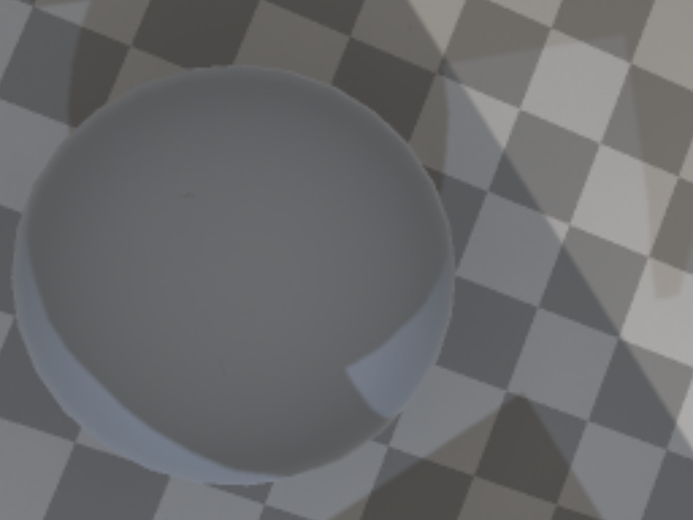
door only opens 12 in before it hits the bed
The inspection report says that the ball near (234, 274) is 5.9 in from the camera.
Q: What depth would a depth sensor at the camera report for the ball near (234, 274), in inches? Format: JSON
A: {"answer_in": 5.9}
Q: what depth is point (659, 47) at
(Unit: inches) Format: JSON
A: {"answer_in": 8.7}
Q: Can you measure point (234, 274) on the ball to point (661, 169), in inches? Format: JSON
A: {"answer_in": 4.5}
